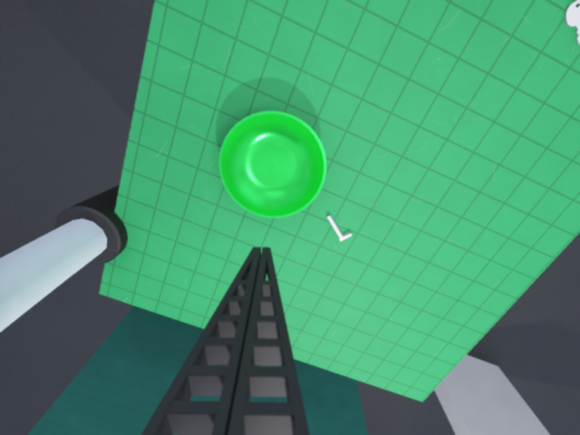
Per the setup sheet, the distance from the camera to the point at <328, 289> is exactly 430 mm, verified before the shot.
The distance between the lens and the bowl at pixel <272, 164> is 354 mm.
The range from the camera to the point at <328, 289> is 430 mm.
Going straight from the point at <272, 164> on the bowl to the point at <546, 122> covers 333 mm.
